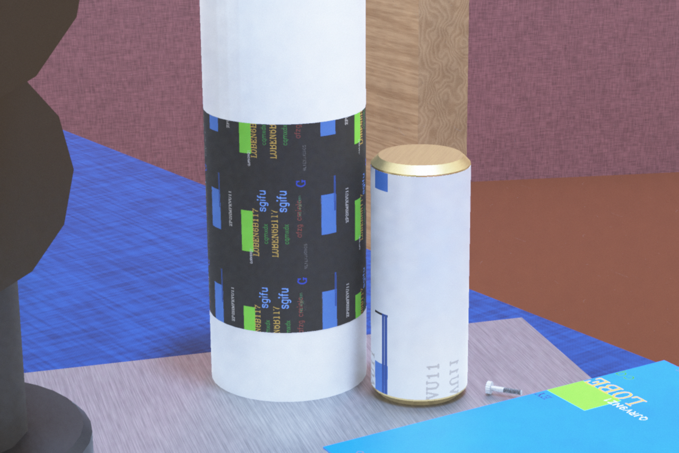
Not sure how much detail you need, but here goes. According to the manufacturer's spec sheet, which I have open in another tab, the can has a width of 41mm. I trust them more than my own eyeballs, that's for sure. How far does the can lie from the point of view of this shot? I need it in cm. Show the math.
Actual span = 4.1 cm (your figure)
Opposite edges: (371, 274), (468, 274)
Span in pixels = 468 - 371 = 97 px
Focal length: about 1650 px
Depth = focal length * actual span / span in pixels = 1650 * 4.1 / 97 = 69.7 cm
